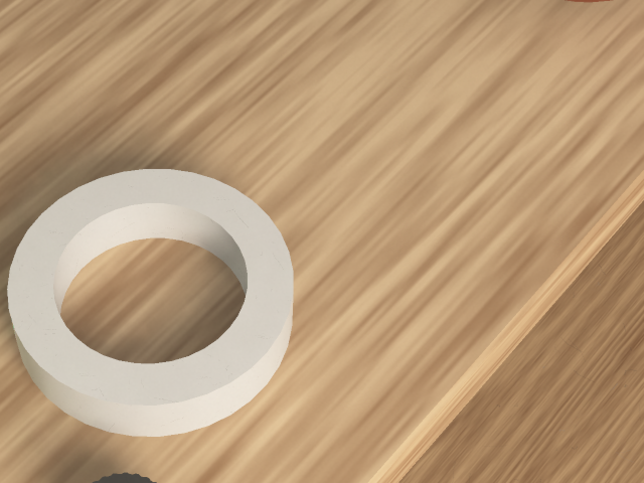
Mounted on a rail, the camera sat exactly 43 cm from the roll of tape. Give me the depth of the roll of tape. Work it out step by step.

Distance from the camera ≈ 43.0 cm (from the question)
There's nothing to calculate: the depth is 43.0 cm.
